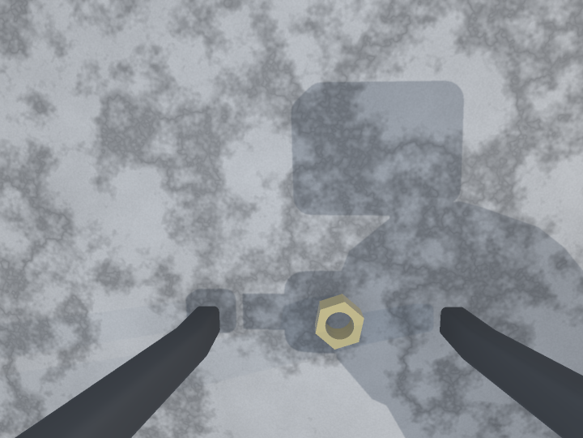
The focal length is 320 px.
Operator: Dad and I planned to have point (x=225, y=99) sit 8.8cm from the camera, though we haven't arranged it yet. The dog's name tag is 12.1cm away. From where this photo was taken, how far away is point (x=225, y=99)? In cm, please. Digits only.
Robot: 11.6
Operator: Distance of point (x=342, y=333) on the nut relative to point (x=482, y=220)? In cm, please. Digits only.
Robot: 6.6
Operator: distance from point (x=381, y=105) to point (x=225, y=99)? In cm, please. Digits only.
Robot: 5.6
